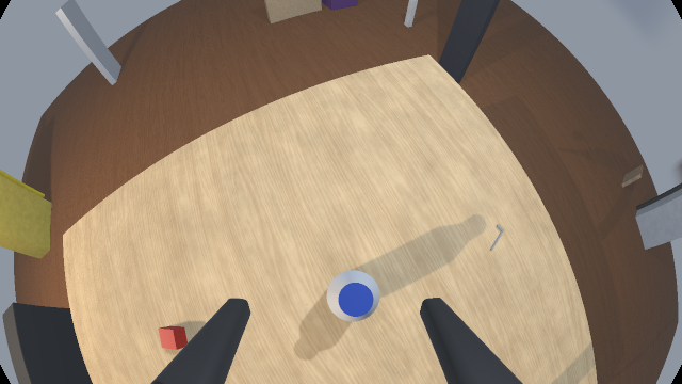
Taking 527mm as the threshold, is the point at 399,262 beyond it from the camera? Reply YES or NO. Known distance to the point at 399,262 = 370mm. NO.
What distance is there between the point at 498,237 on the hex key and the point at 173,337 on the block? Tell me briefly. It comes to 614mm.
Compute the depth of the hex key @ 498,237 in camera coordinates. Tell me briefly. The camera is 378mm from the hex key @ 498,237.
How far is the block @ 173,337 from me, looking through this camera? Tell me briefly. It's 280mm away.
